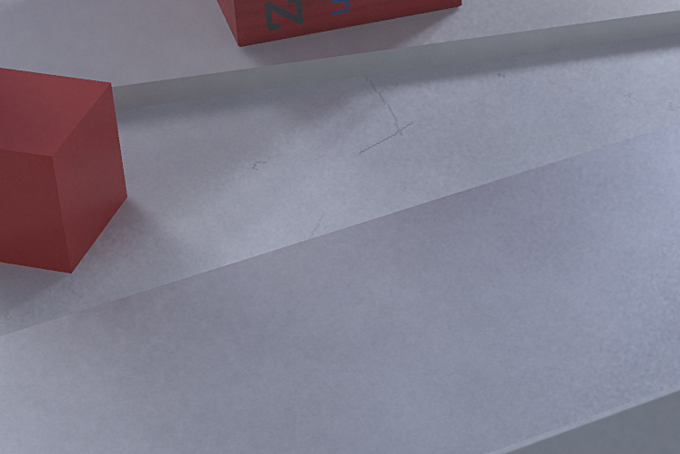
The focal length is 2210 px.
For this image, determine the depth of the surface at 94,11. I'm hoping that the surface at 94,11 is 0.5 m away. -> About 0.647 m.
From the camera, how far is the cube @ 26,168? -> I'd say 0.539 m.
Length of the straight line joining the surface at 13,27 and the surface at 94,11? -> Around 0.024 m.
